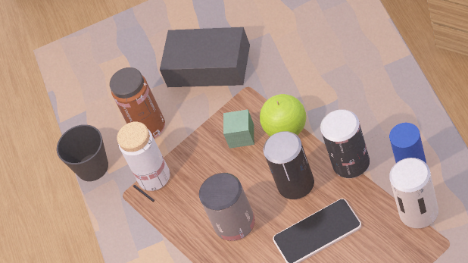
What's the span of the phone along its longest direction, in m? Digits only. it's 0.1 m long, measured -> 0.1
